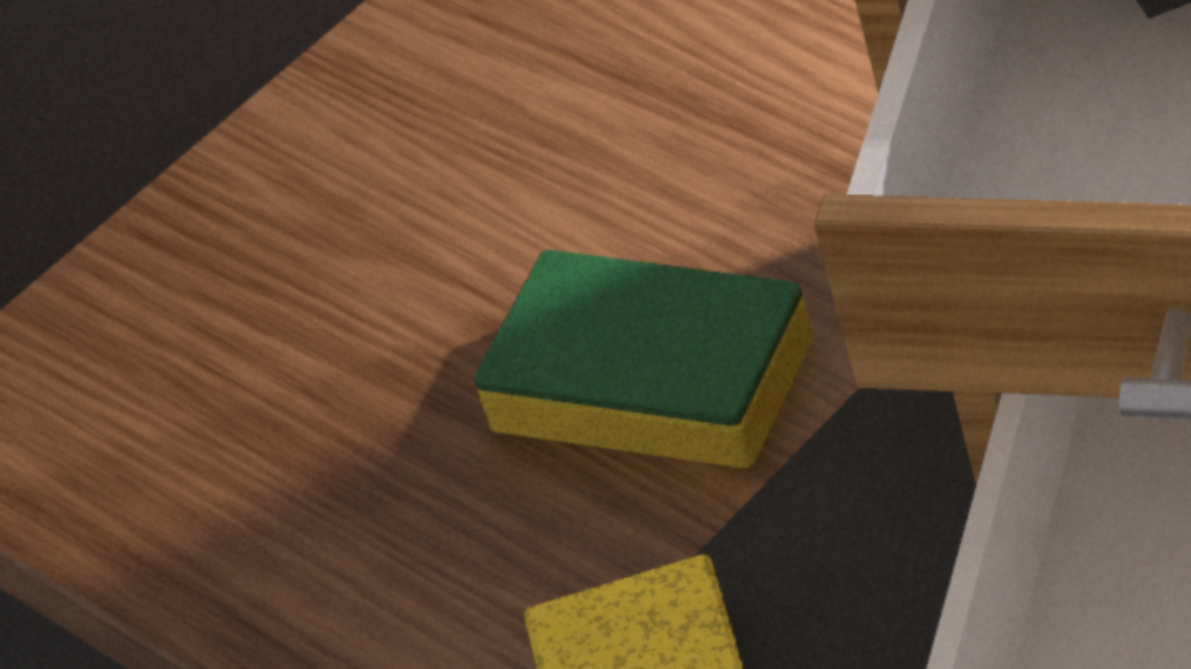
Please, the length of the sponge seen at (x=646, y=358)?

11 centimeters

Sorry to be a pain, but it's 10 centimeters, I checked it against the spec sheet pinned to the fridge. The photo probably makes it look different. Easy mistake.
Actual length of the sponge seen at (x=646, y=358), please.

10 centimeters

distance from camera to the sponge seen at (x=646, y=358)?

157 centimeters

